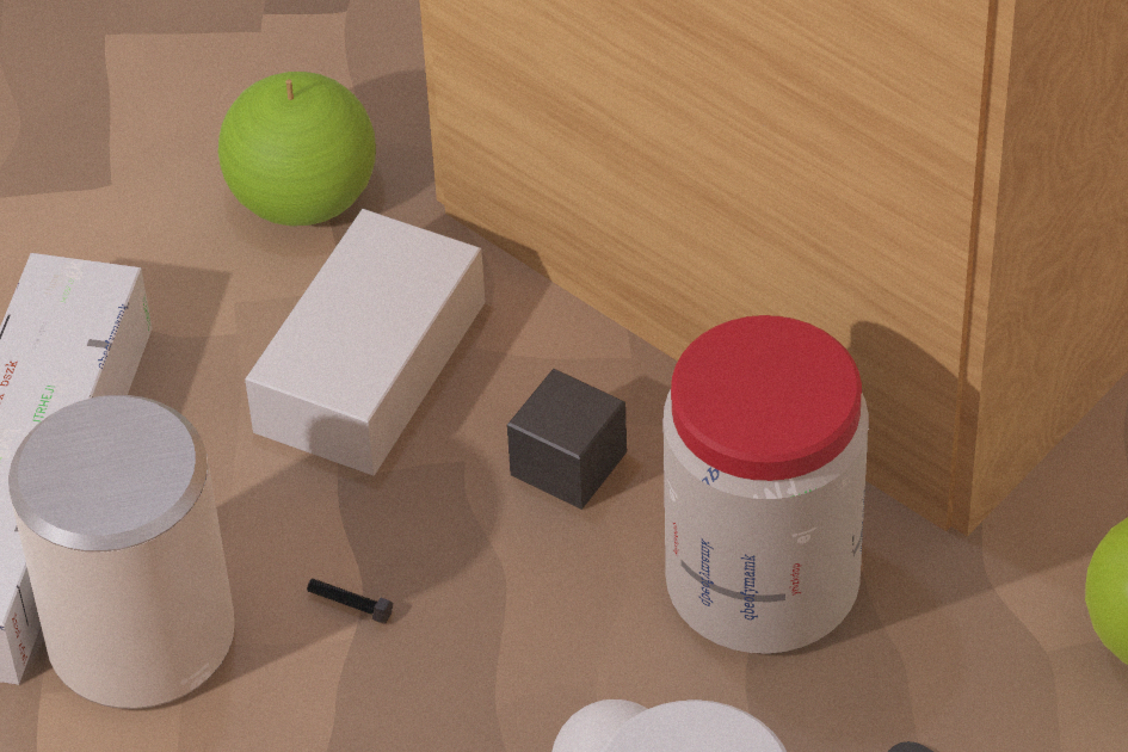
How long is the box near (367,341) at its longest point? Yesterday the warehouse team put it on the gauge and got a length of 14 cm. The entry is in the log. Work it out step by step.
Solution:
True span ≈ 14.0 cm, as given
There's nothing to calculate: the length is 14.0 cm.
